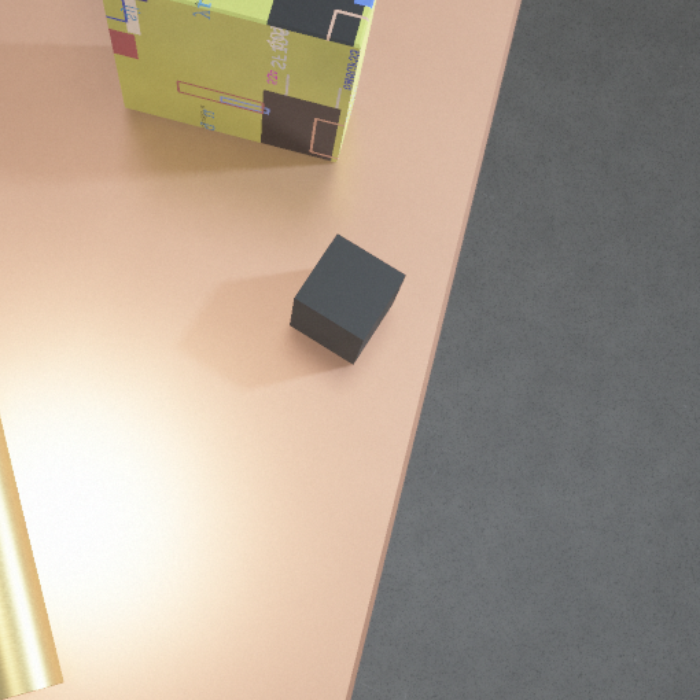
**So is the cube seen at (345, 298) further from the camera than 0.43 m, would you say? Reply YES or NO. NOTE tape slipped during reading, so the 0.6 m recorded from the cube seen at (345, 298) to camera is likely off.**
NO

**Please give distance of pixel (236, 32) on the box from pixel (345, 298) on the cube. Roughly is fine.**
0.09 m

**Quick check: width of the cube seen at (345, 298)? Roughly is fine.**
0.03 m

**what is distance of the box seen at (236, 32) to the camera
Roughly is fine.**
0.29 m

